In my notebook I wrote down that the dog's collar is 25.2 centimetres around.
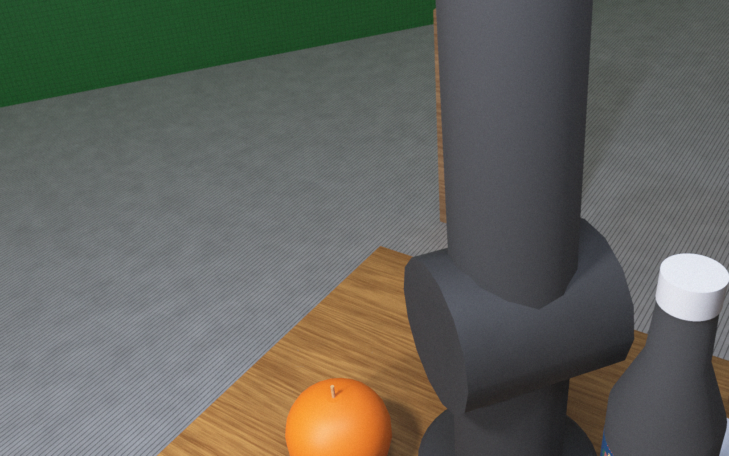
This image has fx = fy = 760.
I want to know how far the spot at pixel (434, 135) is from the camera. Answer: 240.8 centimetres
